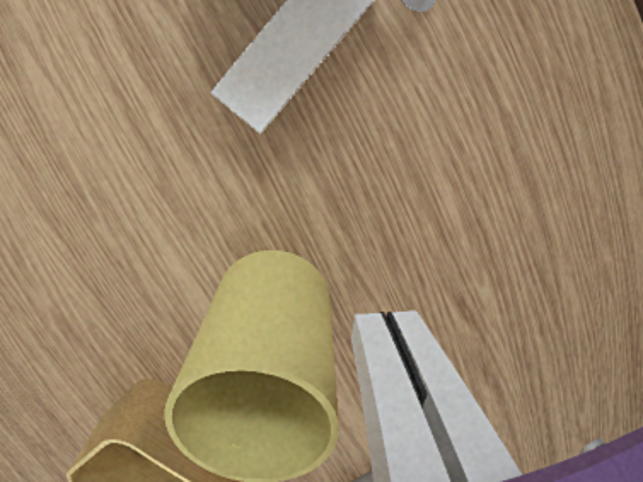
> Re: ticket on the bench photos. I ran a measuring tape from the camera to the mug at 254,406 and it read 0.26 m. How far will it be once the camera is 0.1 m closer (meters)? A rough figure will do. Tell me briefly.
That would be 0.16 m.
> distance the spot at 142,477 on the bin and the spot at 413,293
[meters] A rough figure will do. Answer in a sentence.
In the real scene, the spot at 142,477 on the bin and the spot at 413,293 are separated by 0.32 m, point to point.
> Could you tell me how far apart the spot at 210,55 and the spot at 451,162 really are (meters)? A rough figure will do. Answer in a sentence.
The straight-line distance between the spot at 210,55 and the spot at 451,162 is 0.18 m.
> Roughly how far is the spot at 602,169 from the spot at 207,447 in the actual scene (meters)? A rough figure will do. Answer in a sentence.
Taking depth into account, the spot at 602,169 and the spot at 207,447 are 0.34 m apart.
